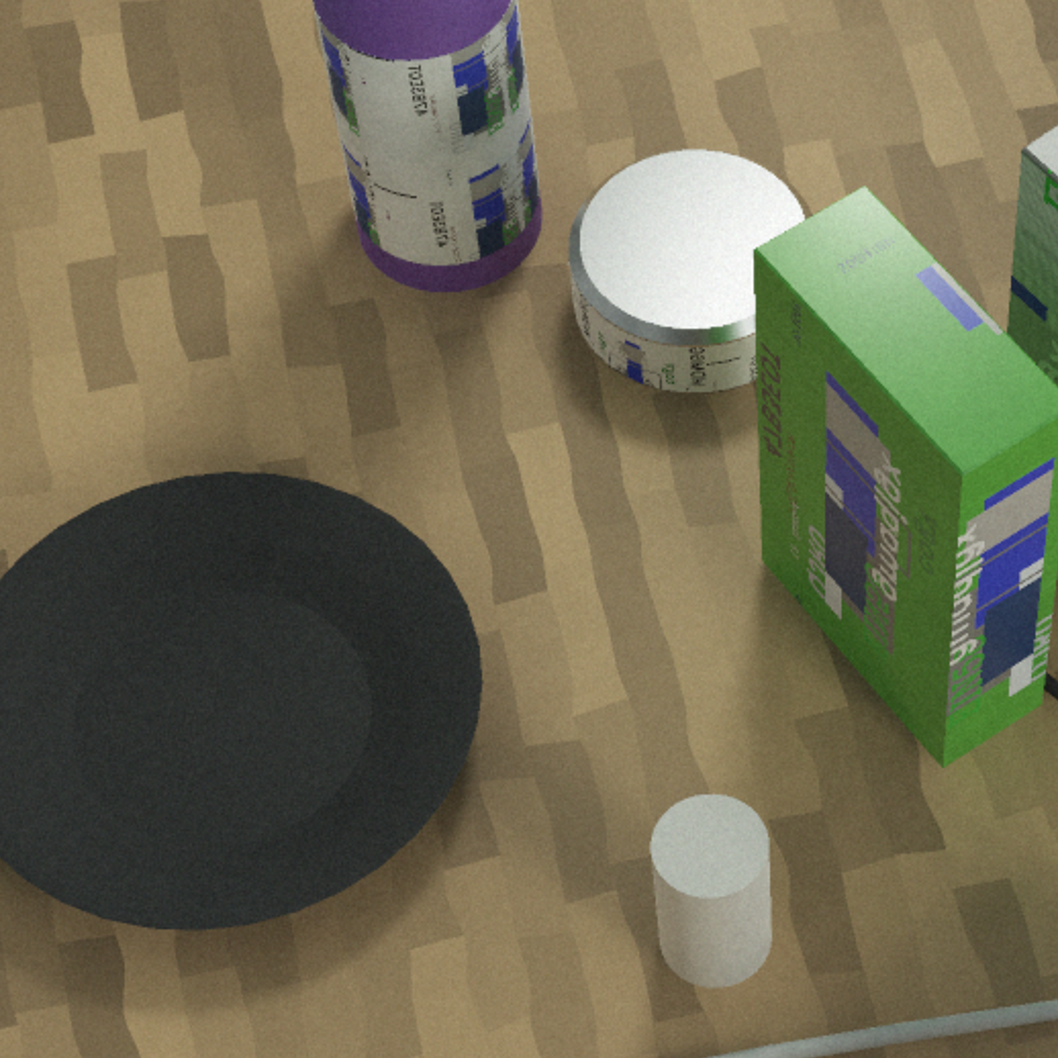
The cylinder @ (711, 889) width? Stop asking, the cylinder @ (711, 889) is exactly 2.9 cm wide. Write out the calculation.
True size ≈ 2.9 cm, as given
No estimate is needed, so the answer is 2.9 cm.
